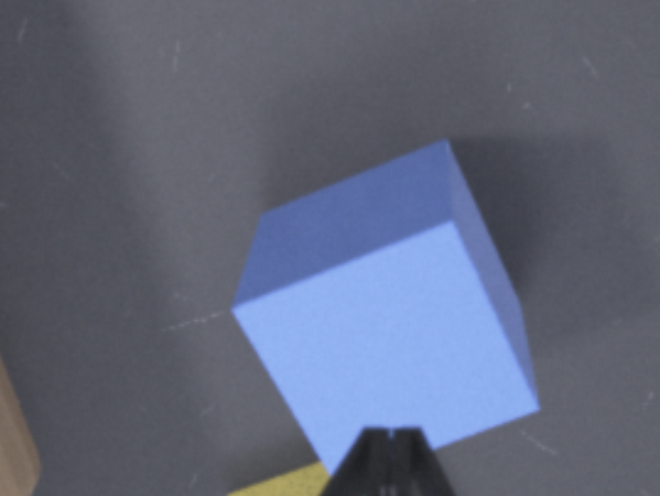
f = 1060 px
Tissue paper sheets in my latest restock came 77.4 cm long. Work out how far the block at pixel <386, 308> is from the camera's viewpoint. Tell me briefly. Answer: The distance from the camera to the block at pixel <386, 308> is 26.5 cm.
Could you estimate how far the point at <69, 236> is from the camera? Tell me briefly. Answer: Along the camera's viewing axis, the point at <69, 236> is 33 cm out.
